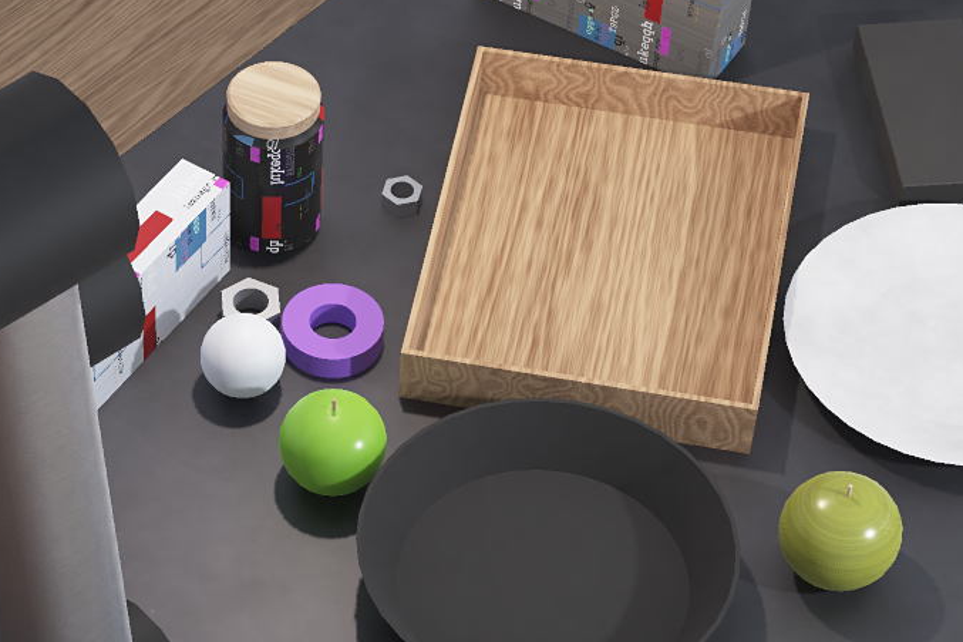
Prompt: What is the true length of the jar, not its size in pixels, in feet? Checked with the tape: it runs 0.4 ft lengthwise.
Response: 0.4 ft

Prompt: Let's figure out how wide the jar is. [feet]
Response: 0.2 ft

